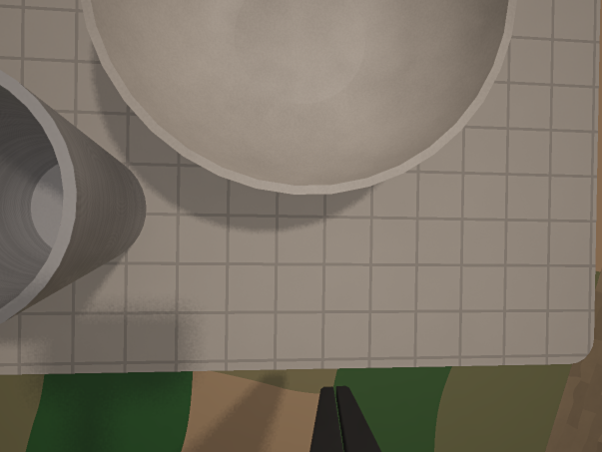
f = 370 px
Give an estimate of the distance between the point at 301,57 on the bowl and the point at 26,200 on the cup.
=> 13.2 cm
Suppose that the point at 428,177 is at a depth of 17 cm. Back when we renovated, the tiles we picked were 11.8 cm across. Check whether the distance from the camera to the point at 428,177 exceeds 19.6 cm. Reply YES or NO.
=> NO
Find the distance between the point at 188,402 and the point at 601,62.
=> 24.9 cm
